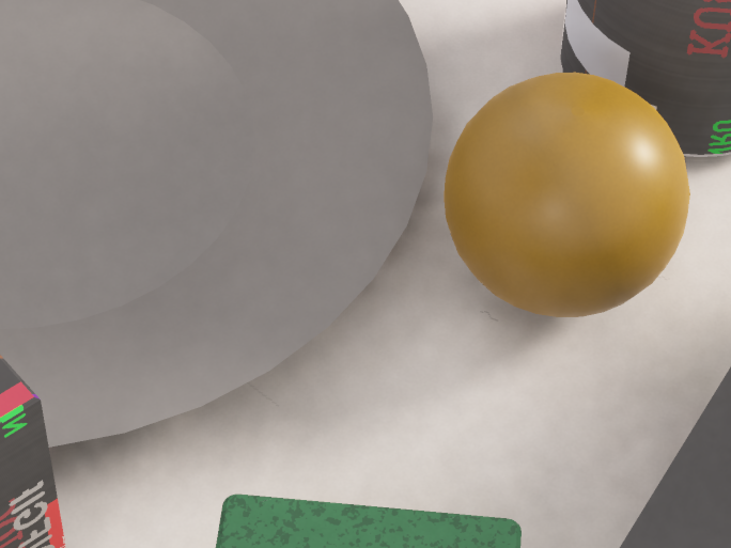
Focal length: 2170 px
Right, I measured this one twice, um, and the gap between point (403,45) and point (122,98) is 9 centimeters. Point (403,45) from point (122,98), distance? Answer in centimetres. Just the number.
9
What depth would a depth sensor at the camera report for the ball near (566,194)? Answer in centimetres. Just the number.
59
